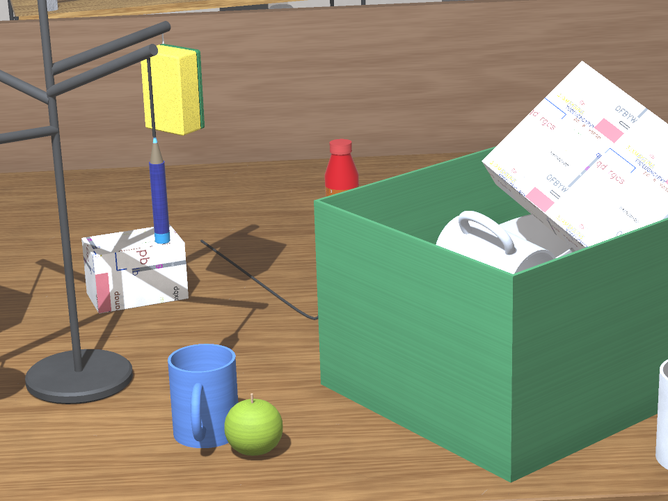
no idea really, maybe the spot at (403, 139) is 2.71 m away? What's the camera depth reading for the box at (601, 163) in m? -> 1.68 m.
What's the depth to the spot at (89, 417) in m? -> 1.71 m.
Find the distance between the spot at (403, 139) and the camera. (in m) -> 2.54 m.
